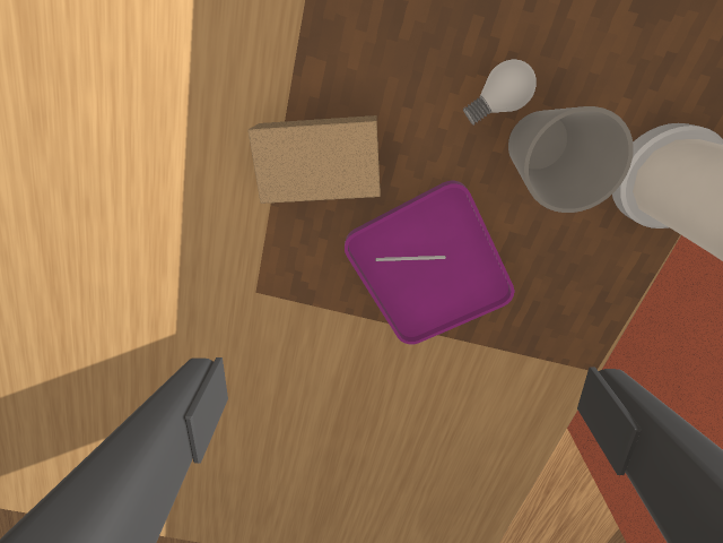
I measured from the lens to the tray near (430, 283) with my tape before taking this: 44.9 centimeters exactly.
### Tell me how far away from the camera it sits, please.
44.9 centimeters

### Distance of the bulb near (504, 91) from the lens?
about 33.8 centimeters

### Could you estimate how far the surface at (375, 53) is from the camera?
about 36.2 centimeters

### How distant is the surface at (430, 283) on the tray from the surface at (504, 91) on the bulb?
about 19.1 centimeters

